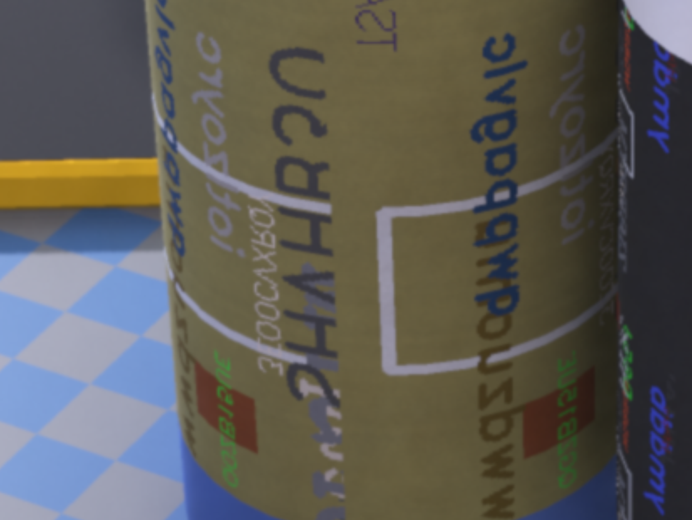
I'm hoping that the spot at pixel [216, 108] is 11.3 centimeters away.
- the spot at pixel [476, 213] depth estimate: 42.3 centimeters
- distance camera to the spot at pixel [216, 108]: 42.4 centimeters
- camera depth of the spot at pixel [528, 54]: 41.5 centimeters
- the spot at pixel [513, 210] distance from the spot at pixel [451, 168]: 1.1 centimeters
